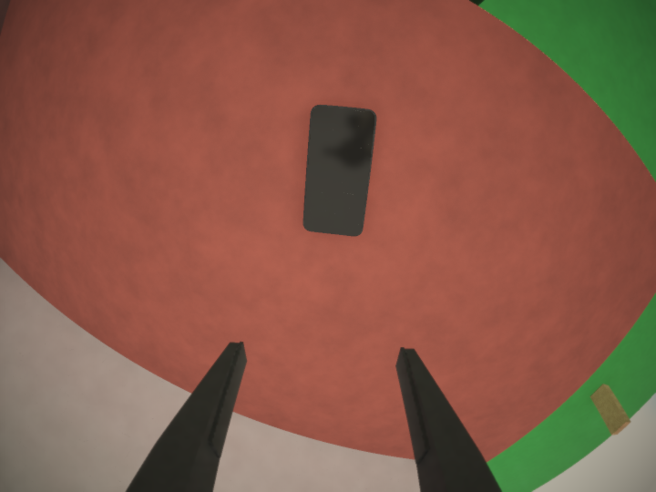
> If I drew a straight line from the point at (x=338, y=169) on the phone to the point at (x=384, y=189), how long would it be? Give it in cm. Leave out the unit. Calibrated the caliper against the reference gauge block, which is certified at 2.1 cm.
5.8
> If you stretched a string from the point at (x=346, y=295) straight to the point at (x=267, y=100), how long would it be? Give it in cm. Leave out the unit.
26.3
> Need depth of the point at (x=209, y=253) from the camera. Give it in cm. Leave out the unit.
38.1
